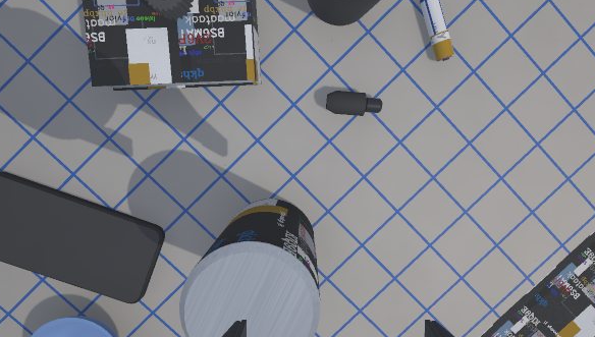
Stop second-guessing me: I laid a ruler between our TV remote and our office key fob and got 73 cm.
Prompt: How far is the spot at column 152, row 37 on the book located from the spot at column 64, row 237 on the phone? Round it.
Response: 18 cm.

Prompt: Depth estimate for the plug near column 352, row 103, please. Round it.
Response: 24 cm.

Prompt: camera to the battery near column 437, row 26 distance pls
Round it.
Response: 24 cm.

